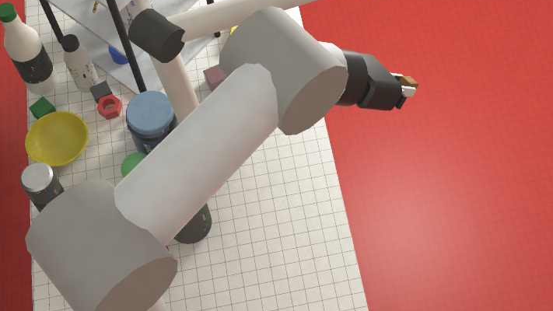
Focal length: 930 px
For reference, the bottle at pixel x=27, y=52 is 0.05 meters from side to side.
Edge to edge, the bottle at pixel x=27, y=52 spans 0.05 meters.
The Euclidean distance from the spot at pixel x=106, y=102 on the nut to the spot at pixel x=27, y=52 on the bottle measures 0.15 meters.
